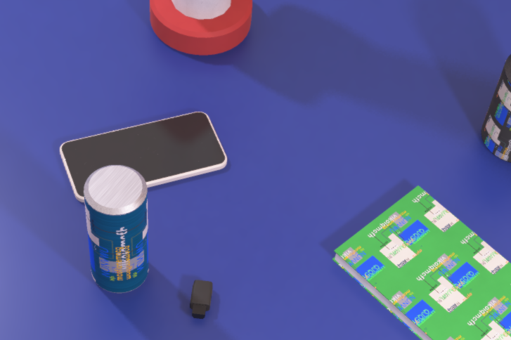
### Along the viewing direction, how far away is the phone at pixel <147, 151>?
1.126 m.

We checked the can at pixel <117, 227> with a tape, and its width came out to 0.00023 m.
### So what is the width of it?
It looks closer to 0.051 m, so I'd double-check that 0.00023 m.

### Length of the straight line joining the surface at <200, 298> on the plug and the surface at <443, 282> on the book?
0.233 m.

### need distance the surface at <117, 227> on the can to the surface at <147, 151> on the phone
0.196 m.

